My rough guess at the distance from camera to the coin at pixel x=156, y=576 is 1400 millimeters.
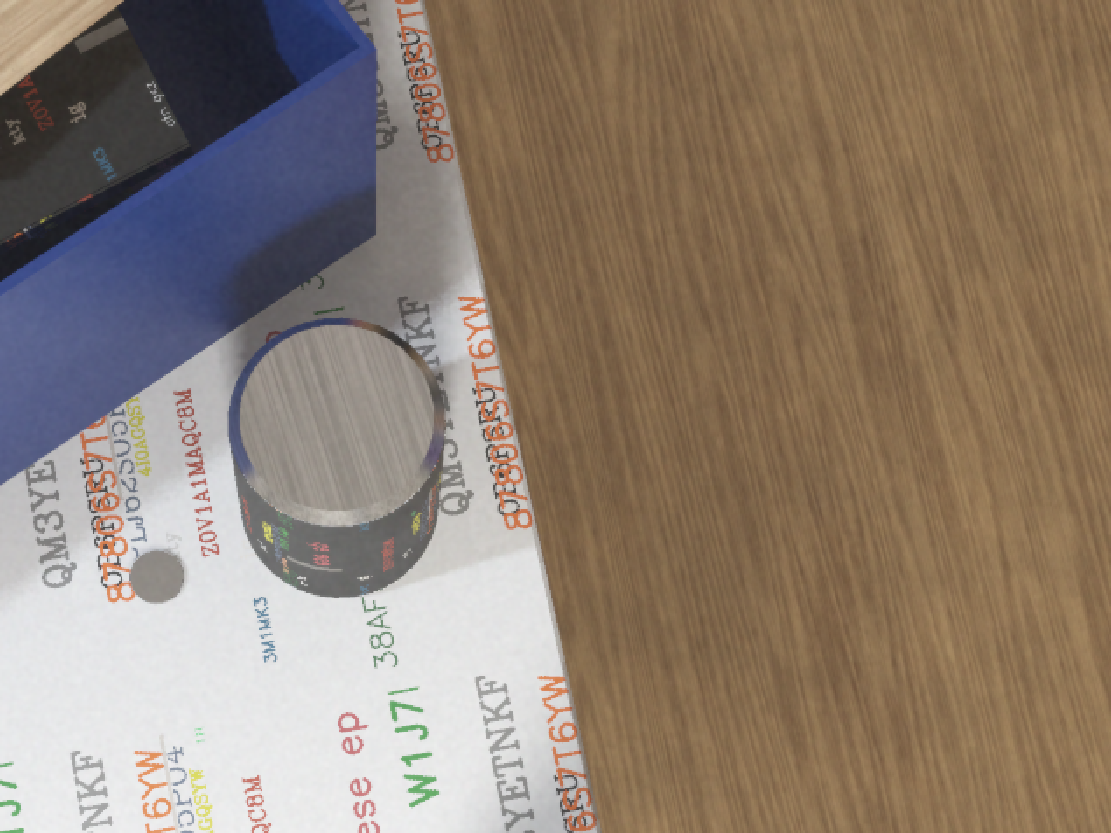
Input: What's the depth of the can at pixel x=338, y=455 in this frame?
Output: 970 millimeters
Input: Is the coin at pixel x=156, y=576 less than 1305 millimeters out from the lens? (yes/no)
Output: yes
